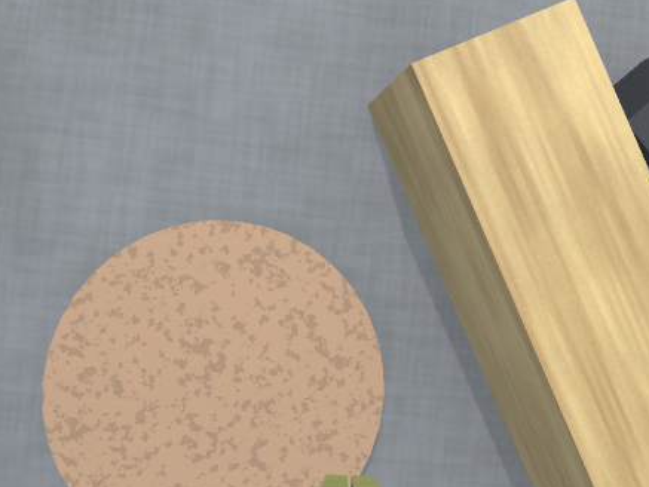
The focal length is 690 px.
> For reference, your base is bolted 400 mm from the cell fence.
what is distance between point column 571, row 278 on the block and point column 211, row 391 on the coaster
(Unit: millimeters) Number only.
102
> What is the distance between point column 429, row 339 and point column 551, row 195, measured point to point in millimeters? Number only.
65
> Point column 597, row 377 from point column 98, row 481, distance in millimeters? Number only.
135
